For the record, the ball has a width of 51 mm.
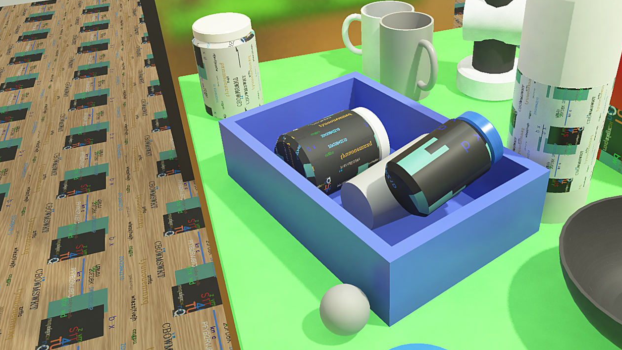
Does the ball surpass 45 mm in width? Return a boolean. true
